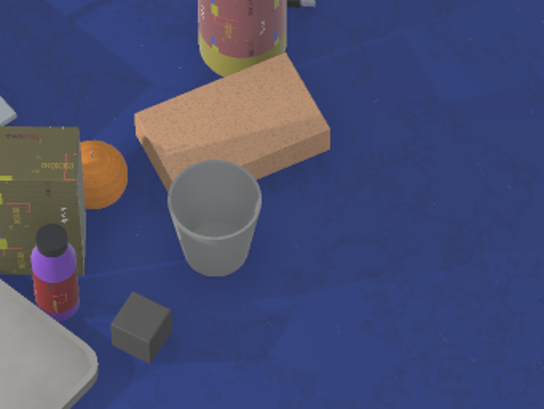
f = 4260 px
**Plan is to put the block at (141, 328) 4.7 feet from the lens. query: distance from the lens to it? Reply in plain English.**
Estimated at 13.4 feet.

